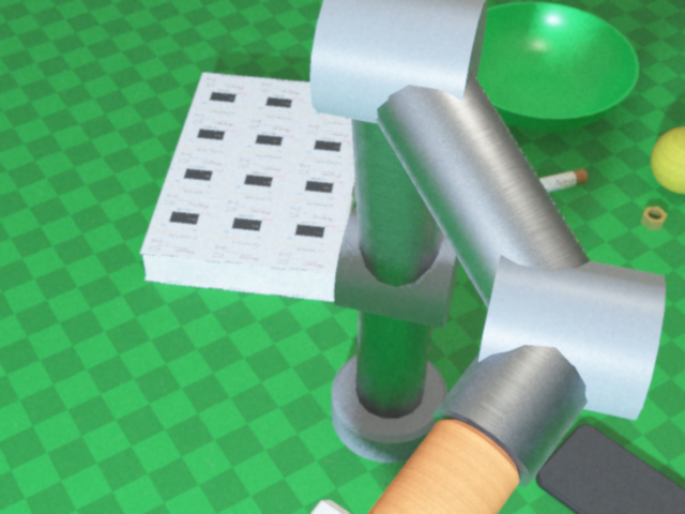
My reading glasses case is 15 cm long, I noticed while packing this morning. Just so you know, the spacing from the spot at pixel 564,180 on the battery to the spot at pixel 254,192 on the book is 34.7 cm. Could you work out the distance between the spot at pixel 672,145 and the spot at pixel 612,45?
approx. 20.4 cm

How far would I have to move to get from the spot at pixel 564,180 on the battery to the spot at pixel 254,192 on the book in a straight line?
34.7 cm

